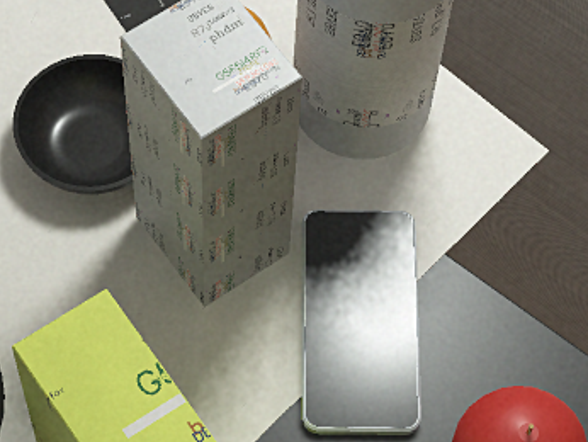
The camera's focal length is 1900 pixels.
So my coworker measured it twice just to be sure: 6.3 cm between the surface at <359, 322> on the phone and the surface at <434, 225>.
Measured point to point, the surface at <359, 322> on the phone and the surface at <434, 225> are 6.3 cm apart.
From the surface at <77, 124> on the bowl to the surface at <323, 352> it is 16.2 cm.
